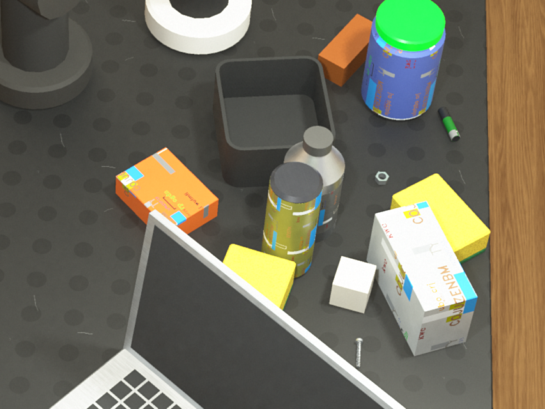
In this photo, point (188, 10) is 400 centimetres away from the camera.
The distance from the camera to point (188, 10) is 400 centimetres.
